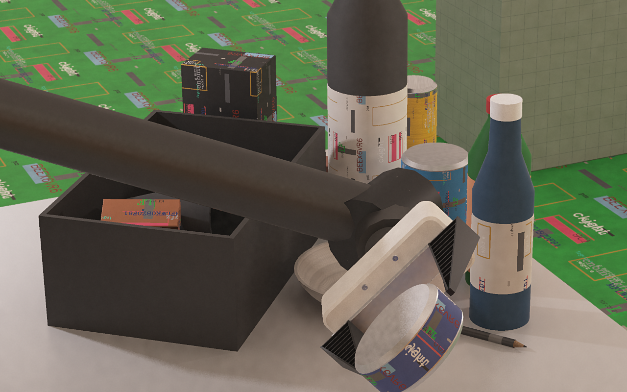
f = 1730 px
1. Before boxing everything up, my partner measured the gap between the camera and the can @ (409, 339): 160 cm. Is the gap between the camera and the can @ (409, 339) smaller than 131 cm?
No.
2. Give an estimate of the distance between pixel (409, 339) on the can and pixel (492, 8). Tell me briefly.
It comes to 346 cm.
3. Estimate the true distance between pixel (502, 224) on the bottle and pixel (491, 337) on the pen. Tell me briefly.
I get 15 cm.
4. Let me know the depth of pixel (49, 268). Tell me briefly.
221 cm from the camera.
